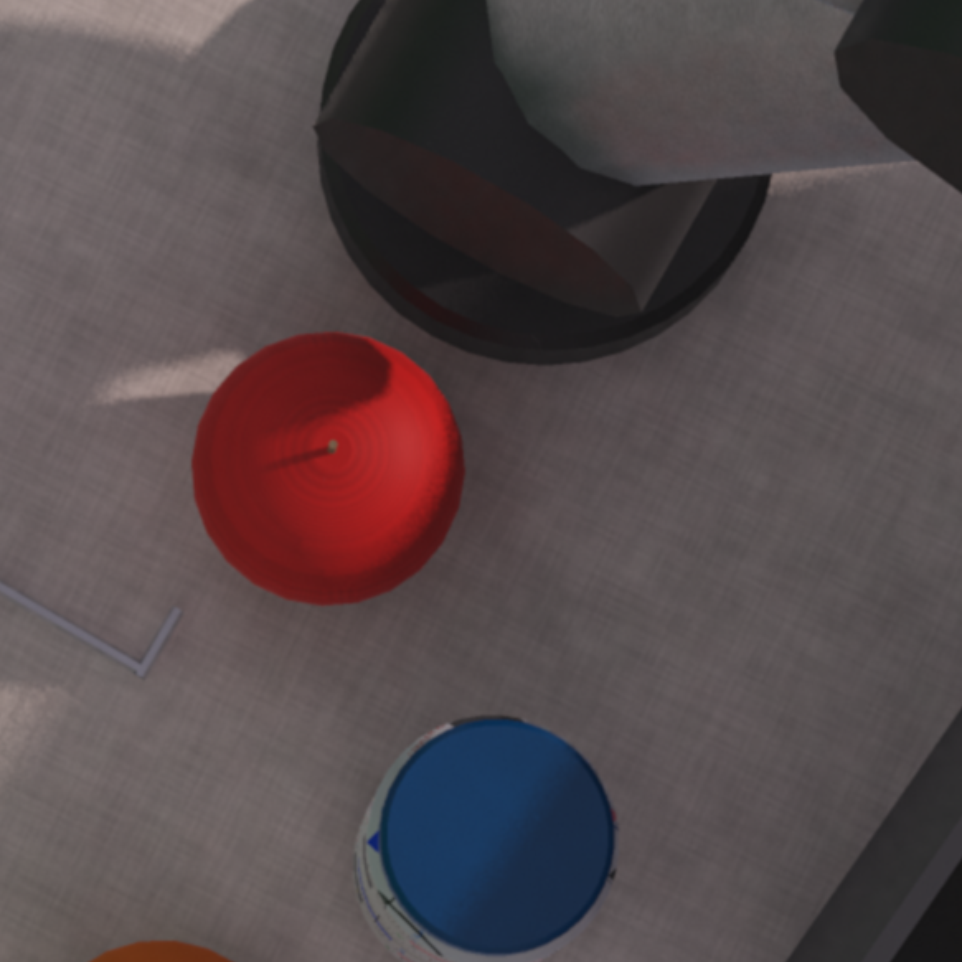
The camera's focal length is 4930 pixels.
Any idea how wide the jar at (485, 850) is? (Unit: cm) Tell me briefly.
roughly 7 cm
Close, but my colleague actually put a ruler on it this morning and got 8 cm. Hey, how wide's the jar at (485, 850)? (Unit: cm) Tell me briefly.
8 cm wide.
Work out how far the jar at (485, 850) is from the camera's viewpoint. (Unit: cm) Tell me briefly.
The camera is 158 cm from the jar at (485, 850).
